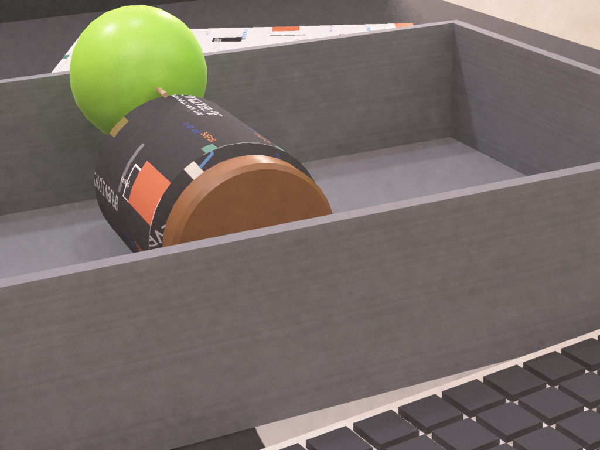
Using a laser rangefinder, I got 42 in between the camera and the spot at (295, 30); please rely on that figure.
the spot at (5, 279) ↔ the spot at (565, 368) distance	8.2 in
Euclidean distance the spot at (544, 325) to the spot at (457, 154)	9.7 in
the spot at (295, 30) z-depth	42 in
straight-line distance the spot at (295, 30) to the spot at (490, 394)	27.1 in
